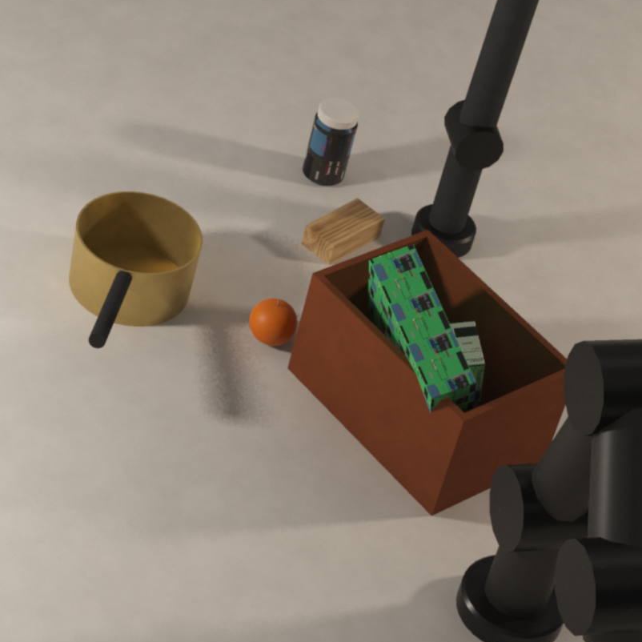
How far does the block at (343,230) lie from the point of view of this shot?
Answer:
3.22 m
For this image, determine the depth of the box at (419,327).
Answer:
2.82 m
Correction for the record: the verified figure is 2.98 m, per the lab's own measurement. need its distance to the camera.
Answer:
2.98 m
